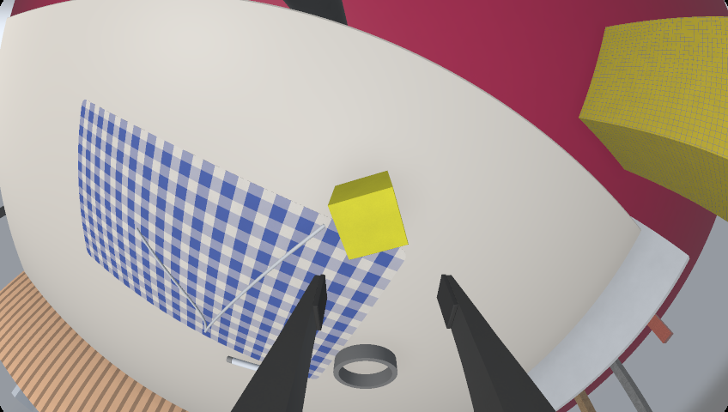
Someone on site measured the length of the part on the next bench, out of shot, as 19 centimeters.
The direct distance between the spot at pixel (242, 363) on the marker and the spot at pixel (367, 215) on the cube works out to 35 centimeters.
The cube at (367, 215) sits 19 centimeters from the camera.
